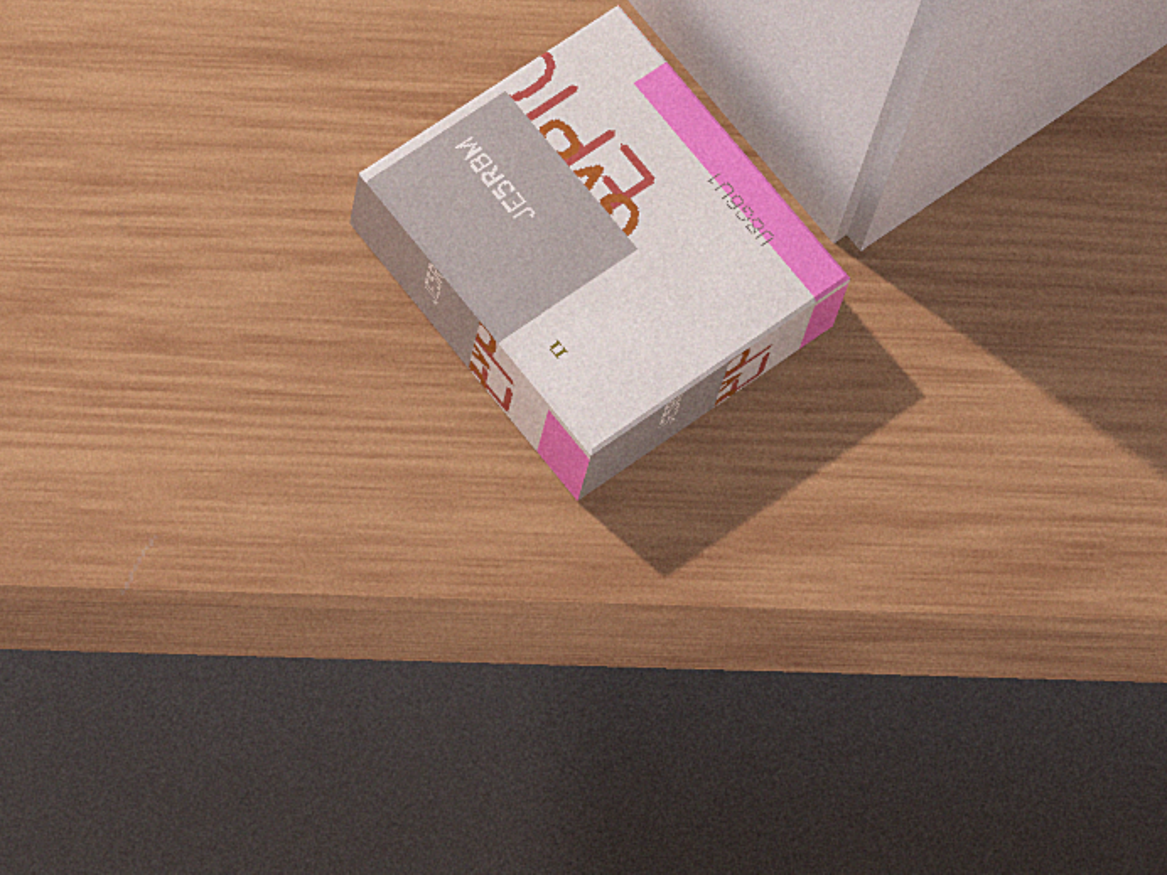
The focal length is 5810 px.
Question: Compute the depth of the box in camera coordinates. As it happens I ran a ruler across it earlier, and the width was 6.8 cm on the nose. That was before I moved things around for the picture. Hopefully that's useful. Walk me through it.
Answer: Physical span = 6.8 cm (given)
Edge pixels: (463, 359), (731, 138)
Span in the image = sqrt((731 - 463)^2 + (359 - 138)^2) = 347 px
Distance from the camera = focal length * physical span / span in the image = 5810 * 6.8 / 347 = 113.9 cm
